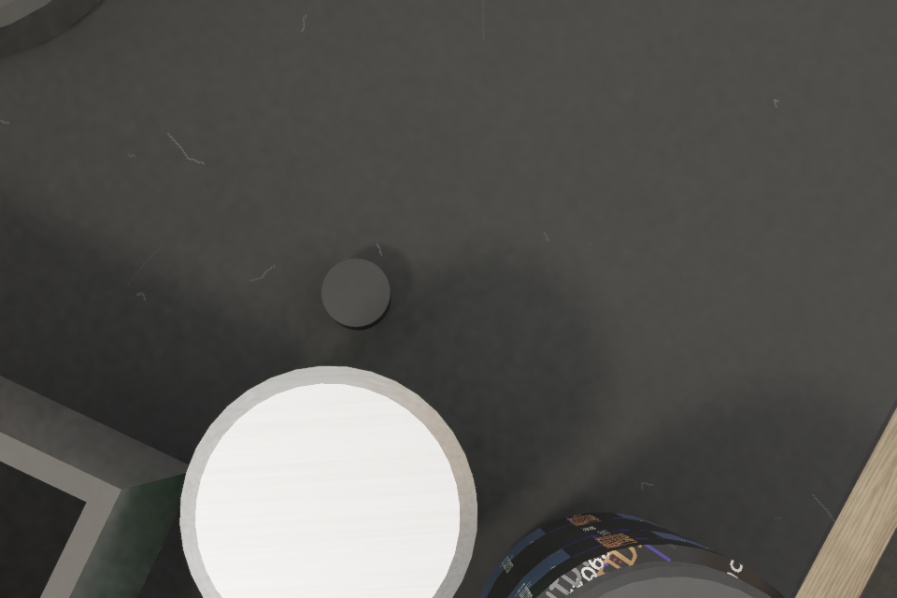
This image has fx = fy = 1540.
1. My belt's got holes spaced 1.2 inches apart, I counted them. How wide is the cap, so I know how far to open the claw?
Roughly 0.8 inches
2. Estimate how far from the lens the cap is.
Roughly 17.5 inches
